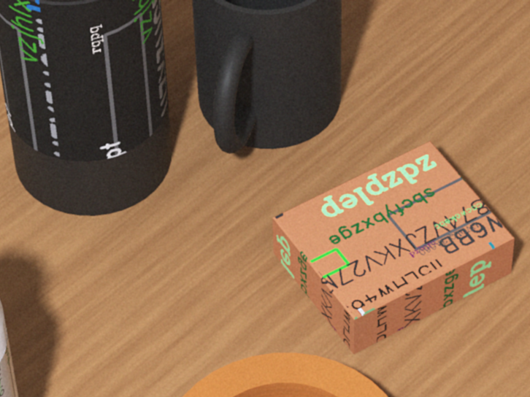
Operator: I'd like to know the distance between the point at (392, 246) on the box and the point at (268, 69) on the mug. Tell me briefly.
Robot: I'd say 10cm.
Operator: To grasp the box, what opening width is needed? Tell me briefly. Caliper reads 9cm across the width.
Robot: 9cm wide.
